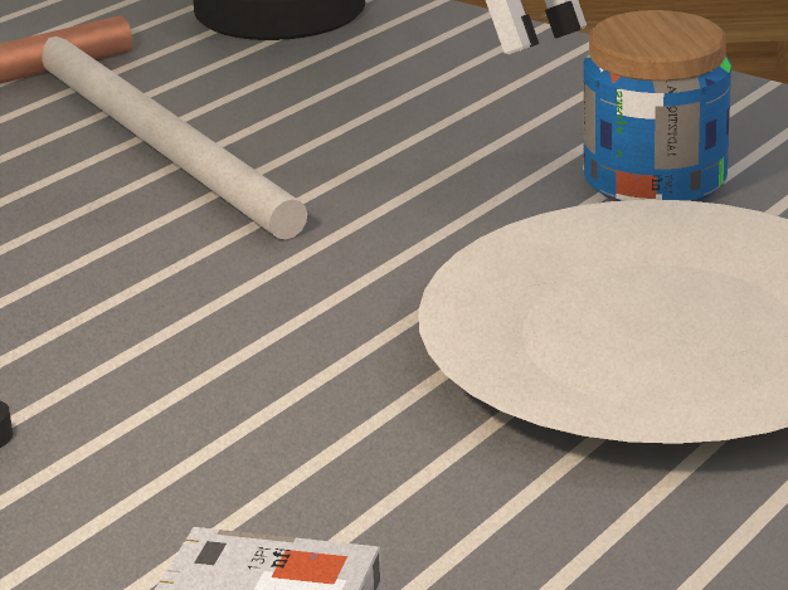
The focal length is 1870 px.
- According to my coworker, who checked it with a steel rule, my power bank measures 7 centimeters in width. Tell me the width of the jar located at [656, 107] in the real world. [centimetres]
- roughly 8.7 cm
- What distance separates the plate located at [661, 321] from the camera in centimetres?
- roughly 100 cm
